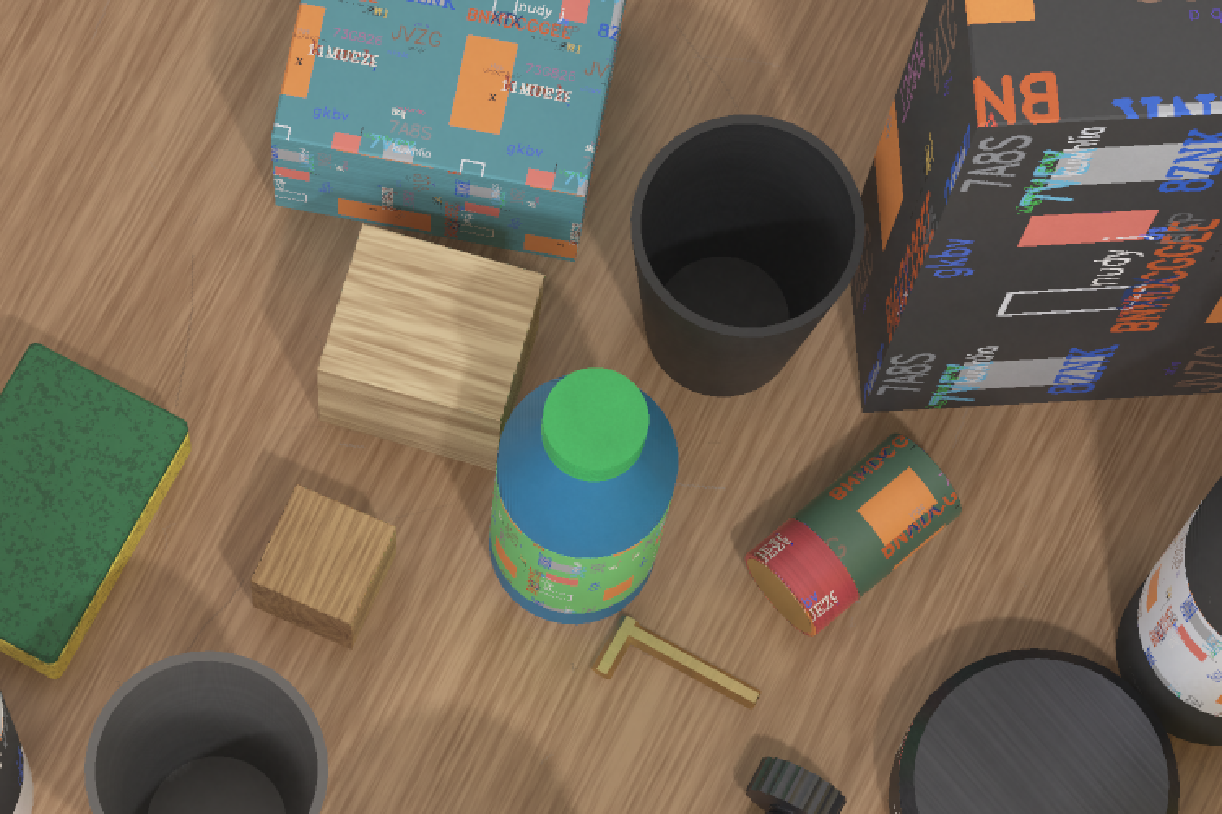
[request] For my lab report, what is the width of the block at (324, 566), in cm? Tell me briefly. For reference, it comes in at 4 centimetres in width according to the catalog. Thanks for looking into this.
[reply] For the block at (324, 566), the width is 4 centimetres.
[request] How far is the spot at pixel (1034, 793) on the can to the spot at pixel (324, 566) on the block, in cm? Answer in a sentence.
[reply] As the crow flies, the spot at pixel (1034, 793) on the can to the spot at pixel (324, 566) on the block is 24 centimetres.
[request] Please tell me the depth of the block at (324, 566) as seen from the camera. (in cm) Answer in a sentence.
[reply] The distance between the lens and the block at (324, 566) is 142 centimetres.
